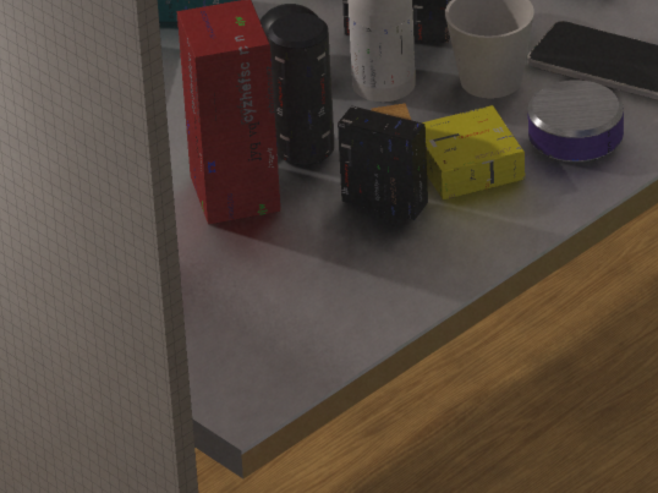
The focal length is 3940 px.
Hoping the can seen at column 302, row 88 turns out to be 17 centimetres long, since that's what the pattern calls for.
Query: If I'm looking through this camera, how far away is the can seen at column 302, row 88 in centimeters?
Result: 346 centimetres
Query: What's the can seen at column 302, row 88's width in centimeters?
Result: 5 centimetres
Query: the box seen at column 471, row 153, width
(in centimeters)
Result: 8 centimetres
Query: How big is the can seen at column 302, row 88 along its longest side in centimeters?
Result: 14 centimetres
